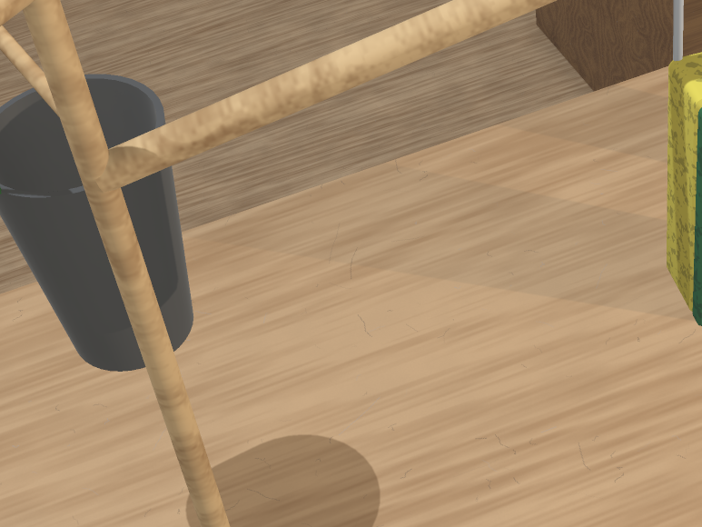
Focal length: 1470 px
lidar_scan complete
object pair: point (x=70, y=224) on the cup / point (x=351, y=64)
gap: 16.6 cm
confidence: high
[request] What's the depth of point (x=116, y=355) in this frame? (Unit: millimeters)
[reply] Approximately 611 millimeters.
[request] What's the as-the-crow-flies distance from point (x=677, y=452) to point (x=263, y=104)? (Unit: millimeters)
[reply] Approximately 351 millimeters.
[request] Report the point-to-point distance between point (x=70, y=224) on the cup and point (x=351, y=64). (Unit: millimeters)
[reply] 166 millimeters.
